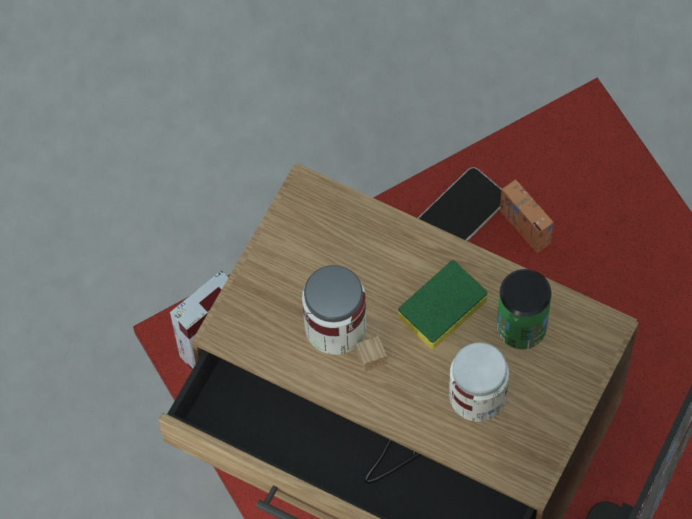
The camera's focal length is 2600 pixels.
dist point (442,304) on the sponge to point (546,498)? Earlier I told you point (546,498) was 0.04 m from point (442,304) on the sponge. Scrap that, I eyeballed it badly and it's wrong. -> 0.29 m
